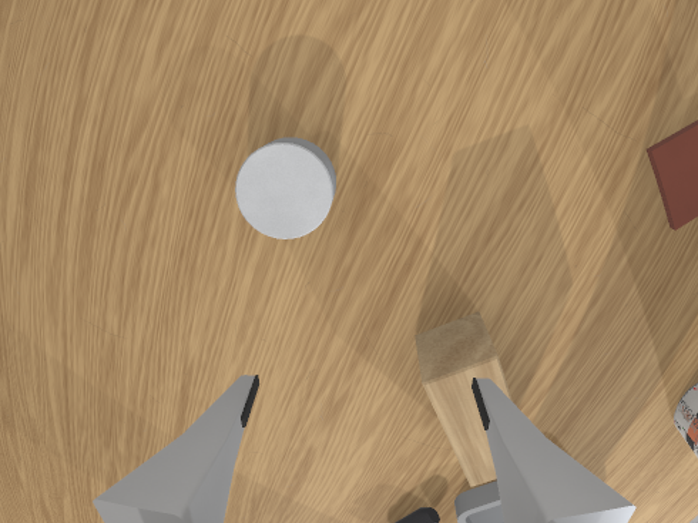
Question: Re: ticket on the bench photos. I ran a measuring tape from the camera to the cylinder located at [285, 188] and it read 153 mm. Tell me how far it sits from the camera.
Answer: 153 mm.

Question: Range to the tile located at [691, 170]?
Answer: Approx. 151 mm.

